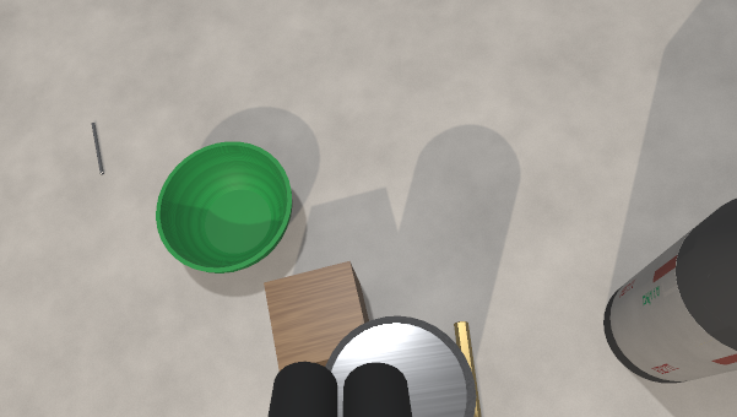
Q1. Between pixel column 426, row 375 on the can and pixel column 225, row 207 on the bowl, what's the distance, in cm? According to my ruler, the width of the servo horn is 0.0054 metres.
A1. ~22.4 cm

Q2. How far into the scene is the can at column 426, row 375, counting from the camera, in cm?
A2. ~24.2 cm

